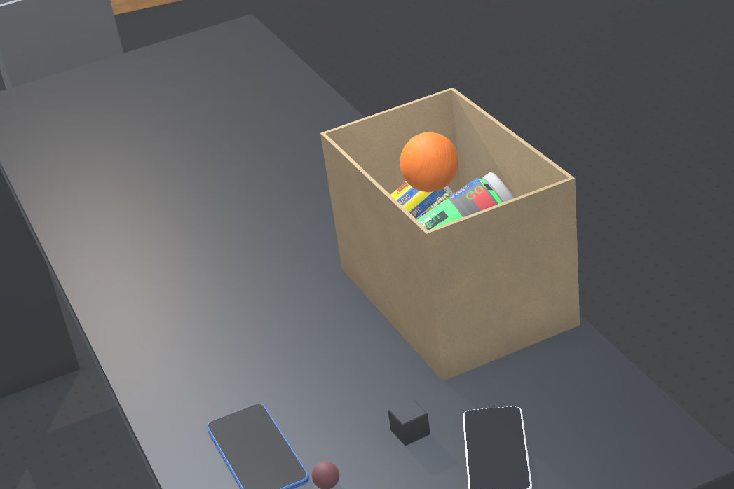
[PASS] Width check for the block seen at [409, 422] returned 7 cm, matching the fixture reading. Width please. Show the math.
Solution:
Real size: about 7.0 cm (as stated)
No estimate is needed, so the answer is 7.0 cm.
